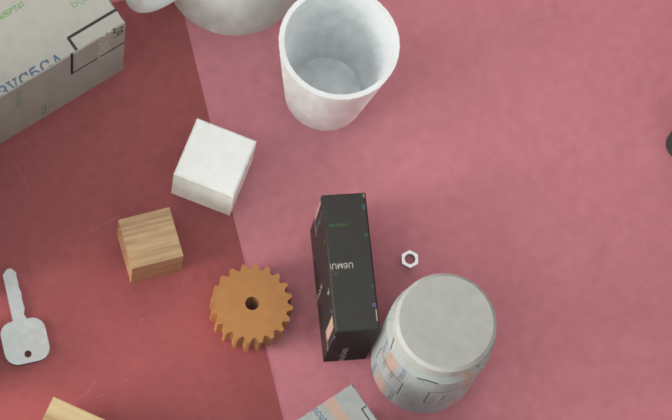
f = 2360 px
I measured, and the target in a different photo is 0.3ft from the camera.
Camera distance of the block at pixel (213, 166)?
I'd estimate 4.5ft.
